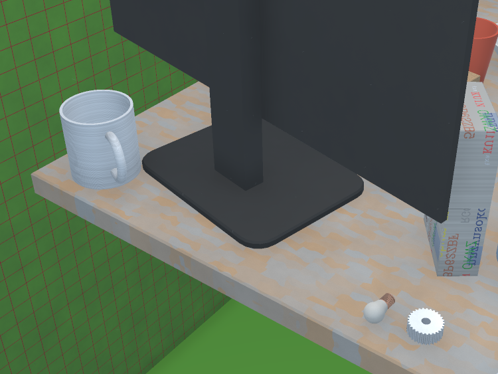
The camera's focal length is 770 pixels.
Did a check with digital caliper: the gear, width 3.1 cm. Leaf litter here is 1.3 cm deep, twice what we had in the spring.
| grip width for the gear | 3.1 cm. |
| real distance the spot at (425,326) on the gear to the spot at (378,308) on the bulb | 4.3 cm. |
